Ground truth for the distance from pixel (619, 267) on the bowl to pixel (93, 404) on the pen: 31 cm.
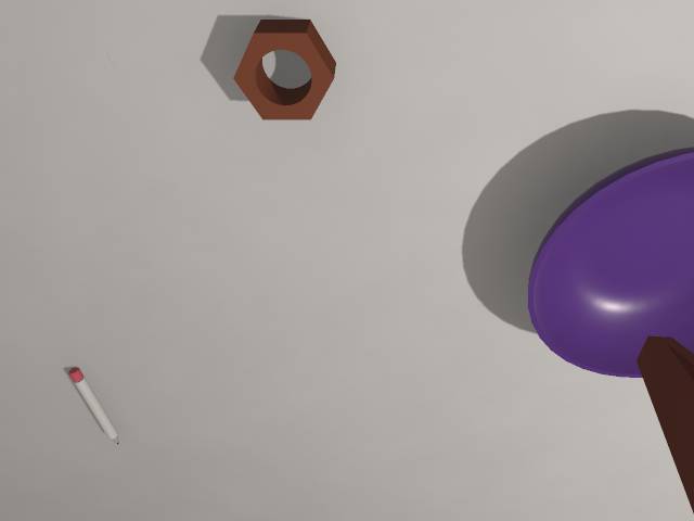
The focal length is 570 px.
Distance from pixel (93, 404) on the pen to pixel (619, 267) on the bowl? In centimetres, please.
The direct distance between pixel (619, 267) on the bowl and pixel (93, 404) on the pen works out to 31 cm.

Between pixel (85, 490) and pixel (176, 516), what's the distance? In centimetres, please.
Pixel (85, 490) and pixel (176, 516) are 7 cm apart.

